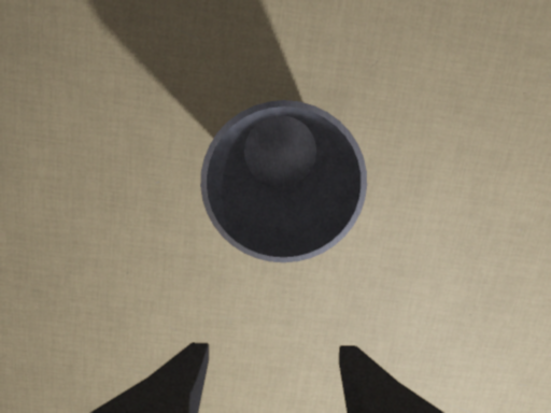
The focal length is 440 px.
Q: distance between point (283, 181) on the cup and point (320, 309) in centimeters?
11.2 centimeters
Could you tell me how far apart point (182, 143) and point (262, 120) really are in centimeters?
I get 6.1 centimeters.
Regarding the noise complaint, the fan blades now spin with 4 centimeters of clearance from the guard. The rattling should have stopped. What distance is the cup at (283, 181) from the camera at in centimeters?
32.1 centimeters or so.
